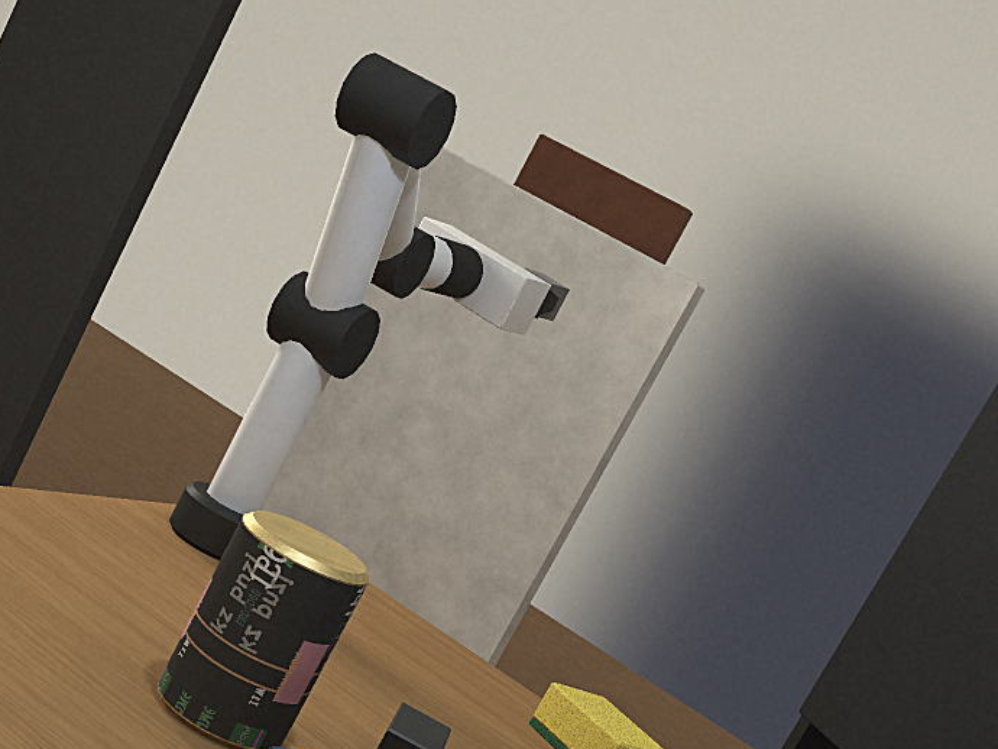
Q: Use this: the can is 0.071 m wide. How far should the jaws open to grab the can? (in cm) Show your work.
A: Physical size = 7.1 cm, as given
There's nothing to calculate: the width is 7.1 cm.
